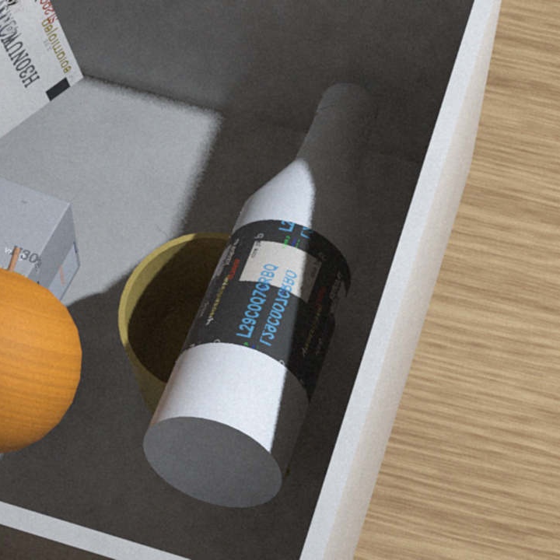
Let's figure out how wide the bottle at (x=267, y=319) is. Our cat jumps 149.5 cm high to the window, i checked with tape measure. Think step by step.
Depth ≈ 69.2 cm
Edge pixels: (217, 266), (338, 318)
Size in pixels = √((338 - 217)² + (318 - 266)²) = 132 px
Focal length ≈ 1560 px
Actual size = depth · size in pixels / focal length = 69.2 · 132 / 1560 = 5.9 cm
